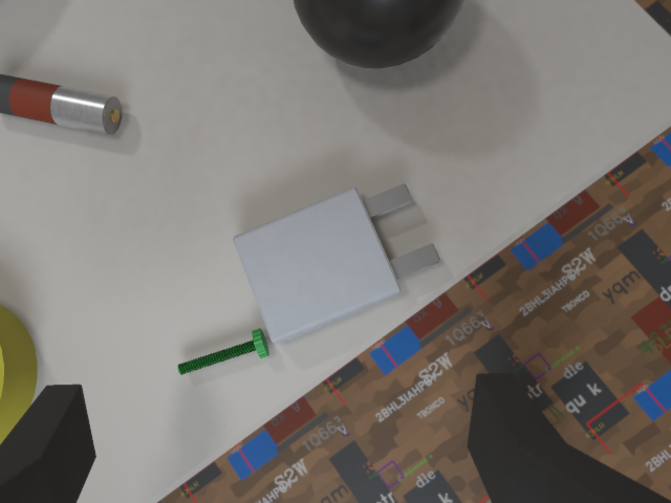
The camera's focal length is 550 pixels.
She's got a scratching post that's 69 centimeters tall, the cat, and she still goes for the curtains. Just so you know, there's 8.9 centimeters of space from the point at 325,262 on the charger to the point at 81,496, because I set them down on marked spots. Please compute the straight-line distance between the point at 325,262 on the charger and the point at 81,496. 8.9 centimeters
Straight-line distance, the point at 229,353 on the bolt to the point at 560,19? 12.9 centimeters
